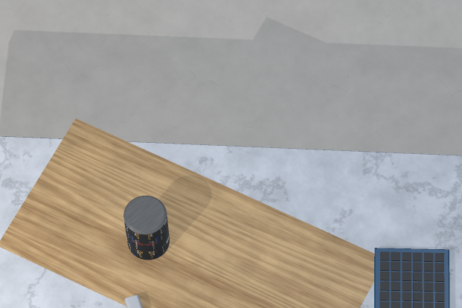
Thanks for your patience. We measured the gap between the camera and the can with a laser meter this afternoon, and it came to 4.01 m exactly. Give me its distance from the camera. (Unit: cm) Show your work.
Depth = 401.0 cm (given)
There's nothing to calculate: the depth is 401.0 cm.
